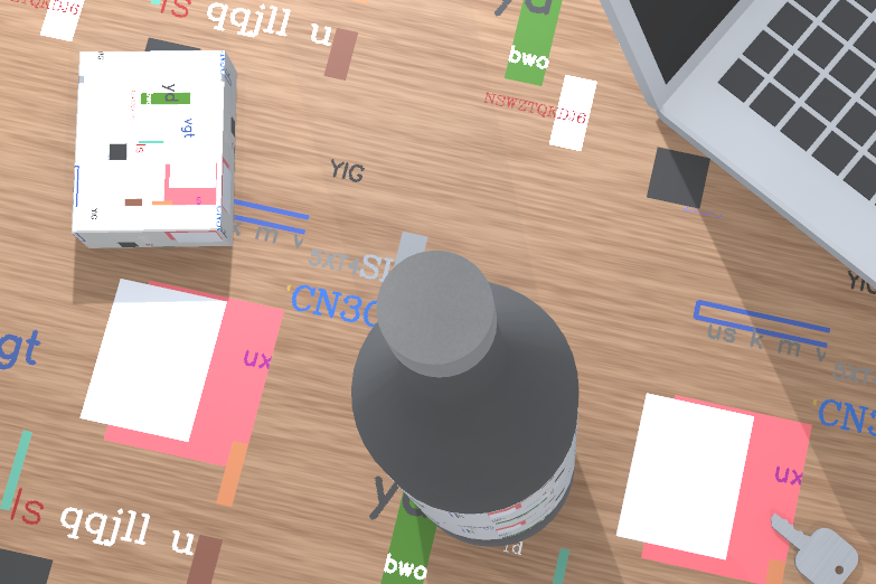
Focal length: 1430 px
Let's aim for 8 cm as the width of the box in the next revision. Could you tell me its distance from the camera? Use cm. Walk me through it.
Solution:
True size: about 7.1 cm
Opposite edges: (76, 147), (234, 151)
Size in pixels = sqrt((234 - 76)^2 + (151 - 147)^2) = 158 px
Distance = focal length * true size / size in pixels = 1430 * 7.1 / 158 = 64.3 cm
